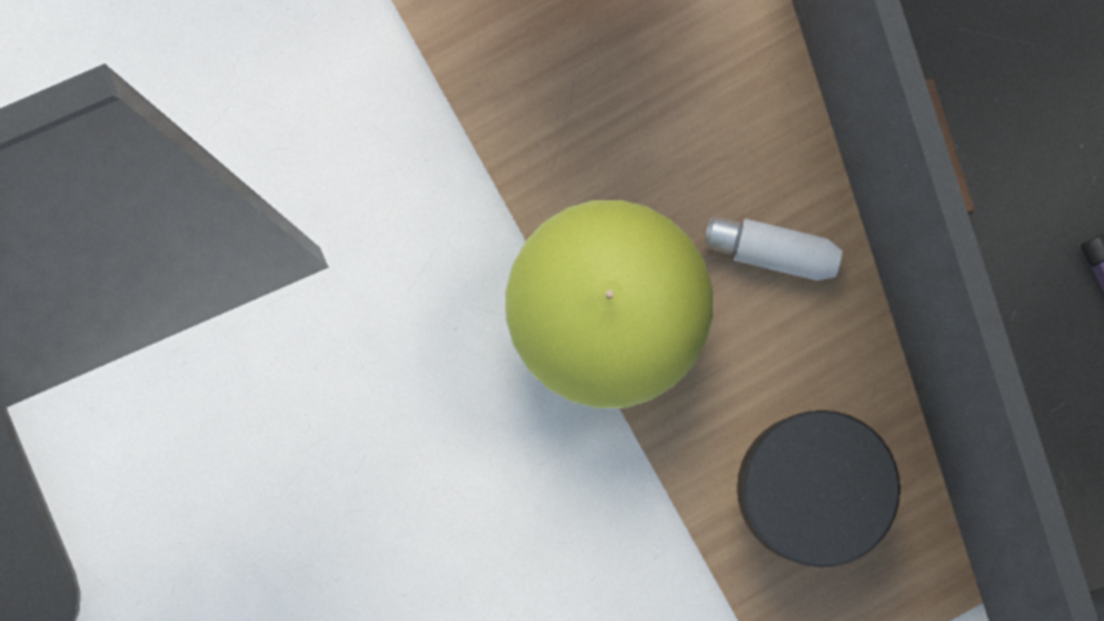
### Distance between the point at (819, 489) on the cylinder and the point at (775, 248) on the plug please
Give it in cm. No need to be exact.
About 10 cm.

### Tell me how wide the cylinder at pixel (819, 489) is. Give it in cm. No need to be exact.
About 6 cm.

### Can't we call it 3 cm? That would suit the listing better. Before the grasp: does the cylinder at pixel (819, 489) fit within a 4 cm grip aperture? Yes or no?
No.

